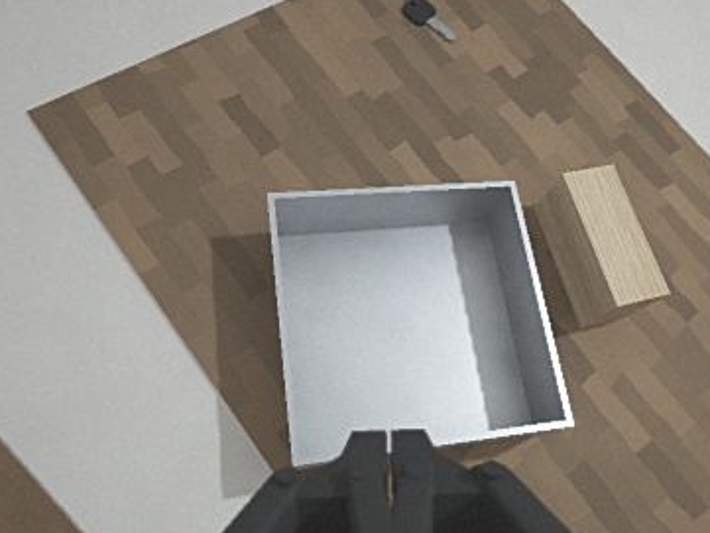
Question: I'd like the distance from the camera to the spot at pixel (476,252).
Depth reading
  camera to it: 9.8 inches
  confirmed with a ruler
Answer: 9.8 inches, as you mentioned.

